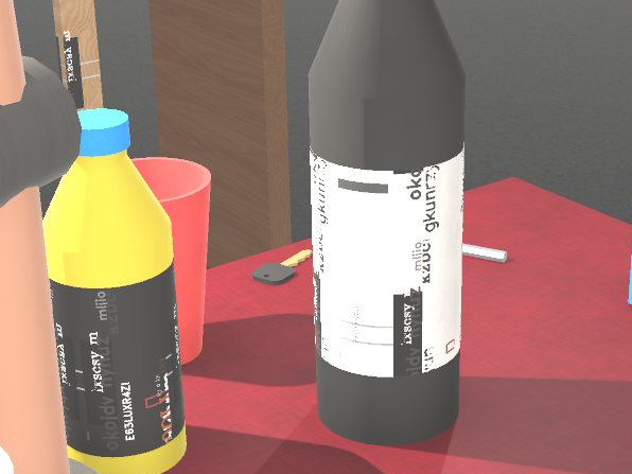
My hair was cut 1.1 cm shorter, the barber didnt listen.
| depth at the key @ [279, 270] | 92.1 cm |
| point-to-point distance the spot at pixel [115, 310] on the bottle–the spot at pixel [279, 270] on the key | 26.4 cm |
